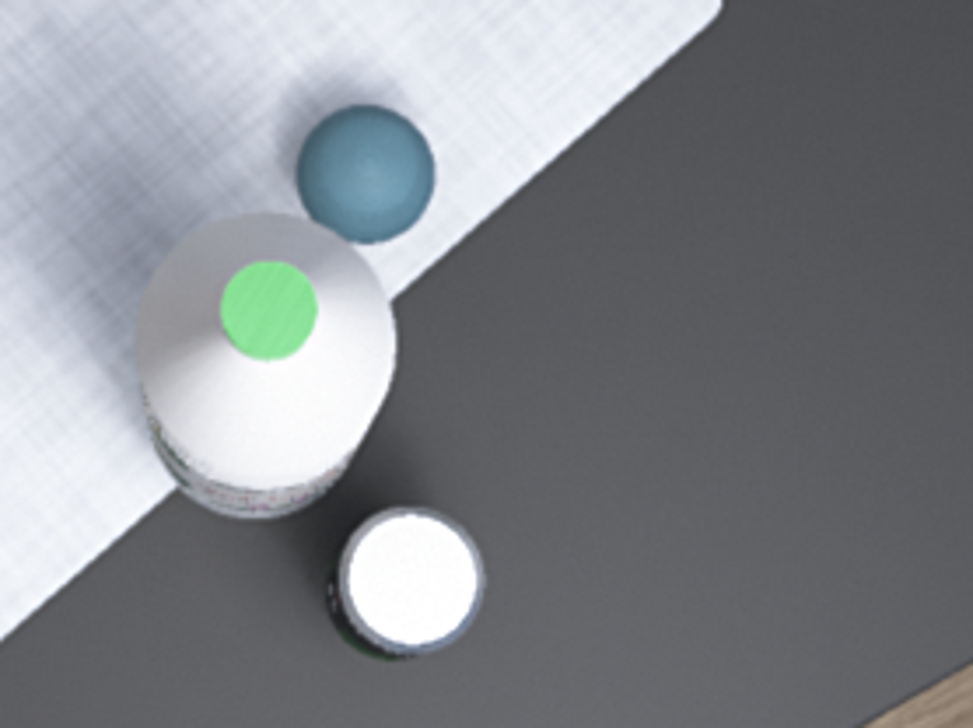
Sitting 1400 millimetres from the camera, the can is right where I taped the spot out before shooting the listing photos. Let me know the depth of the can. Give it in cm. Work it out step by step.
Depth: about 140.0 cm (from the question)
So the depth is 140.0 cm.
